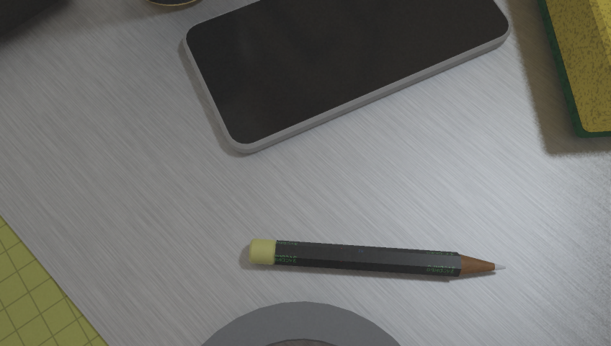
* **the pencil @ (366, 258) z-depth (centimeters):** 21
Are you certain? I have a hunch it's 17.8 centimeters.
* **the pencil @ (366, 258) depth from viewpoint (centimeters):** 21
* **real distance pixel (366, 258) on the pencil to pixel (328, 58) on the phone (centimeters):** 10.1
